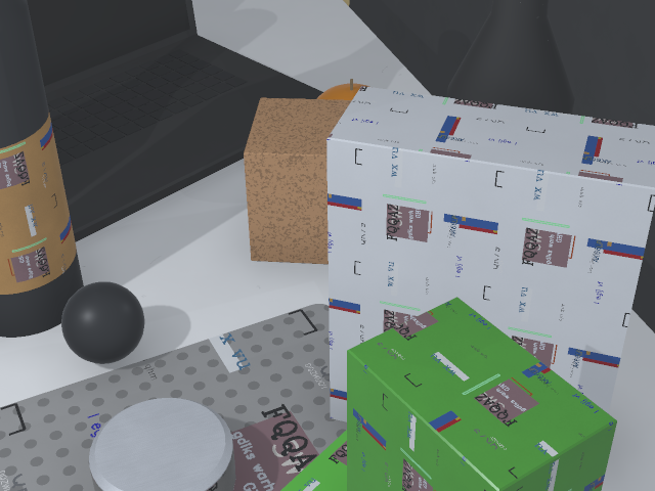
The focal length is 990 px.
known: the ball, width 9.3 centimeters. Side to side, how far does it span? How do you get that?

Real size ≈ 9.3 cm (given)
Answer: 9.3 cm
